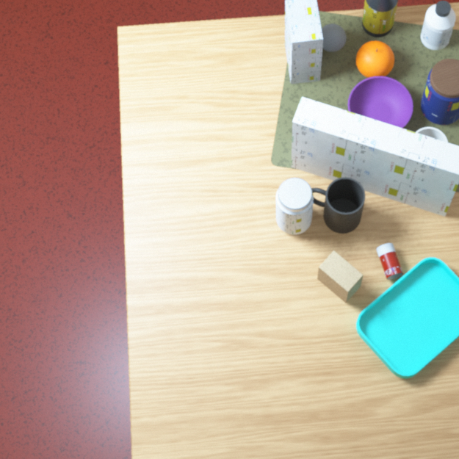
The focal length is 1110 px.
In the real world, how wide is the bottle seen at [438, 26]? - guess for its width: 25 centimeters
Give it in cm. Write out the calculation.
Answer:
Depth ≈ 217.9 cm
Endpoints: (424, 21), (452, 29)
Size in the image = √((452 − 424)² + (29 − 21)²) = 29 px
True size = depth × size in the image ÷ focal length = 217.9 × 29 ÷ 1110 = 5.7 cm
